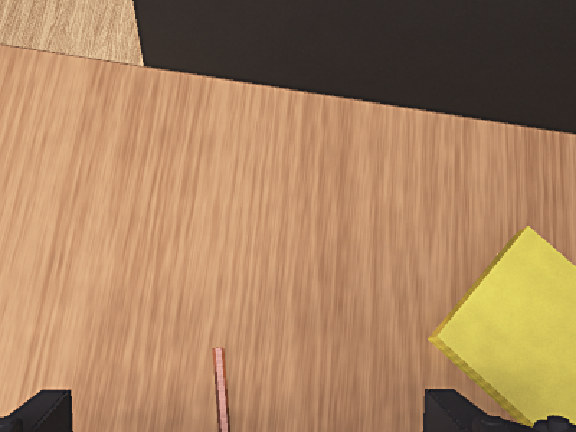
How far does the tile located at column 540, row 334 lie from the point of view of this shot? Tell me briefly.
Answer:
Roughly 239 mm from the viewpoint.
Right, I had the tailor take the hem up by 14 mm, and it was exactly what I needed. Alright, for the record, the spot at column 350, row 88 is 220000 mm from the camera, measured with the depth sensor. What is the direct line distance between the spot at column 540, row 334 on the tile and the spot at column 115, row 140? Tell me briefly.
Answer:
202 mm or so.
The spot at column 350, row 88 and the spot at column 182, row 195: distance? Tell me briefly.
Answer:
~555 mm
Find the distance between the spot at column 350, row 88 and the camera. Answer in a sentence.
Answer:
It looks closer to 762 mm, so I'd double-check that 220000 mm.
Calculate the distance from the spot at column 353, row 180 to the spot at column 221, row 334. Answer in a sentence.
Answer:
I'd say 93 mm.
